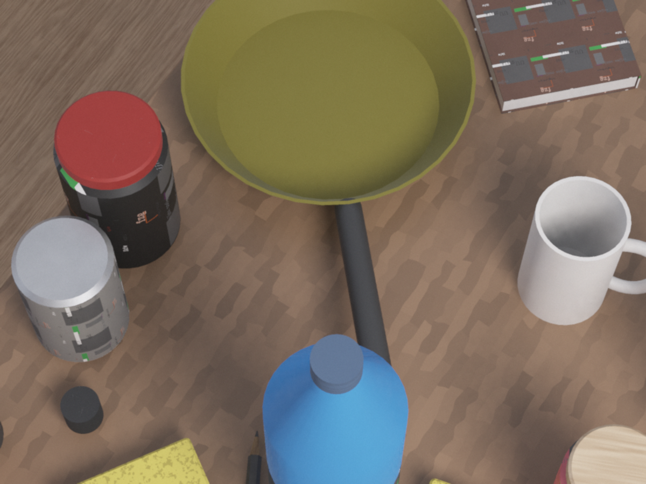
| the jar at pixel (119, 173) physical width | 83 millimeters |
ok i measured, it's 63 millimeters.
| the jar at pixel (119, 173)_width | 63 millimeters |
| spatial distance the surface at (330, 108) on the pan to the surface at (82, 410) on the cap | 254 millimeters |
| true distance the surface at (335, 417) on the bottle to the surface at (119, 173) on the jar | 235 millimeters |
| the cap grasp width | 22 millimeters |
